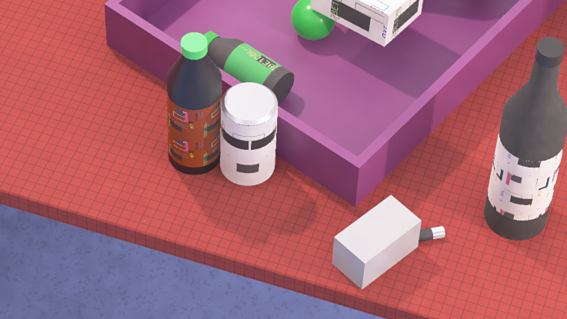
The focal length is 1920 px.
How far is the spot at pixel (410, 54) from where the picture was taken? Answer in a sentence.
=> In camera coordinates, the spot at pixel (410, 54) has a depth of 2.45 m.
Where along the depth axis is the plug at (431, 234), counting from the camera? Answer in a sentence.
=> The distance from the camera to the plug at (431, 234) is 2.26 m.
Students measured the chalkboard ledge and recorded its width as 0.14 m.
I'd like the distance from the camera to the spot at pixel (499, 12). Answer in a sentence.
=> The spot at pixel (499, 12) is at a depth of 2.5 m.
